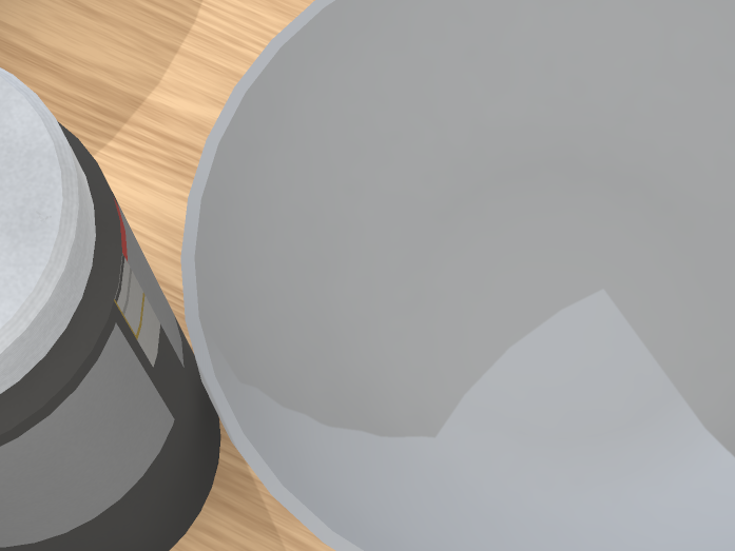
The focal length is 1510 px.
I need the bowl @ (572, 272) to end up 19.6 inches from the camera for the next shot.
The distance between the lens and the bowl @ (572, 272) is 14.1 inches.
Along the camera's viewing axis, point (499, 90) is 14.7 inches out.
